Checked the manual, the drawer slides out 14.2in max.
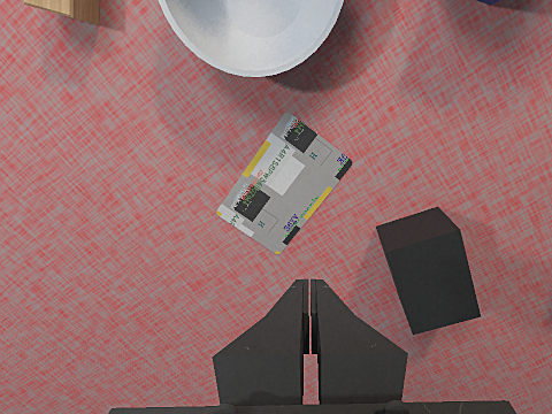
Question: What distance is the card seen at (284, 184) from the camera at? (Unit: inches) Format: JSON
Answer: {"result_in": 8.7}

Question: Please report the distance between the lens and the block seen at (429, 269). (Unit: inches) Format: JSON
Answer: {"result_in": 7.4}

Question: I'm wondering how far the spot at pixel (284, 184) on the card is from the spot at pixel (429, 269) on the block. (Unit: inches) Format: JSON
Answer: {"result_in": 4.1}

